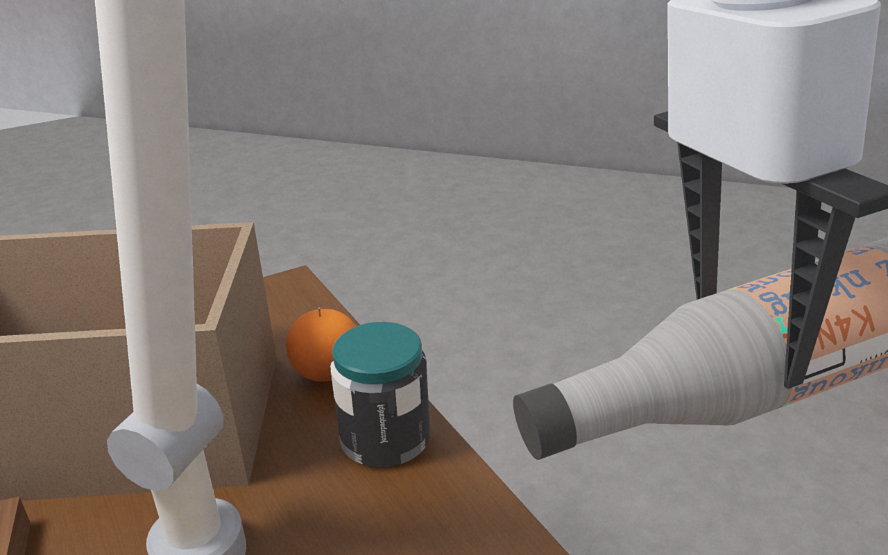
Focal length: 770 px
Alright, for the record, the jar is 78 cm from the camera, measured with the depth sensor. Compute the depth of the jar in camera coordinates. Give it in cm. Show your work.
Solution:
Depth ≈ 78.0 cm (as stated)
No estimate is needed, so the answer is 78.0 cm.
